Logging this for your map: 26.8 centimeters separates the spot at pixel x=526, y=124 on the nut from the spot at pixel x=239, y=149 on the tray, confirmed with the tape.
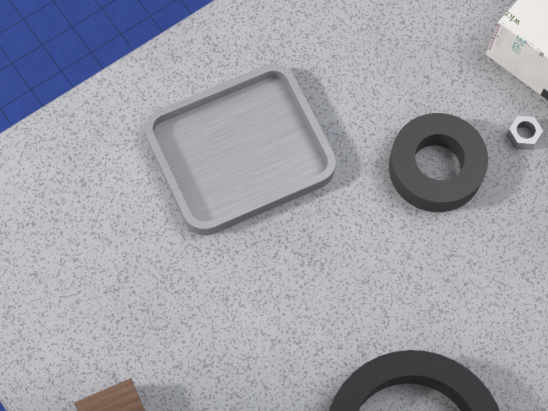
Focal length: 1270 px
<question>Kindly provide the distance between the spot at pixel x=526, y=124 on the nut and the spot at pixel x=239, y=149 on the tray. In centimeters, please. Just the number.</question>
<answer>26.8</answer>
